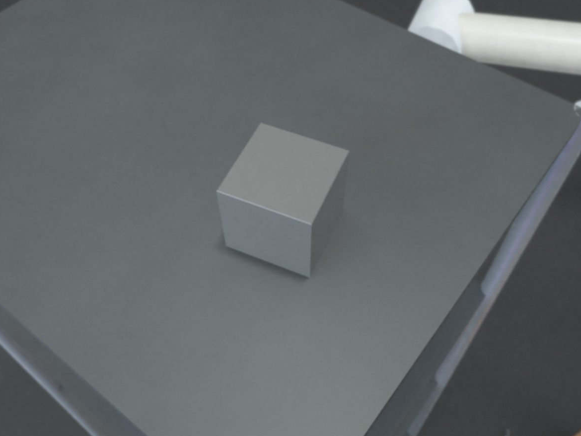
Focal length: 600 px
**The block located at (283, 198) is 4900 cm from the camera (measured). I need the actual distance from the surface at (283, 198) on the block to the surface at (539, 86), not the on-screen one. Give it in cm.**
101 cm

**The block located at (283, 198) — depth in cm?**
4900 cm can't be right. It looks like about 21.2 cm.

